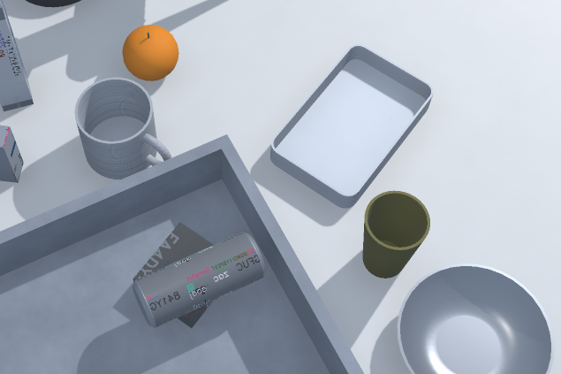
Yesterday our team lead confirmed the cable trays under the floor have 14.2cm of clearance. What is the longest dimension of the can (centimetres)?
About 13.6cm.
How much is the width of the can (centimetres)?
About 5.2cm.
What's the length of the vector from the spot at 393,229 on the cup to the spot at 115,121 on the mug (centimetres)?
About 35.7cm.
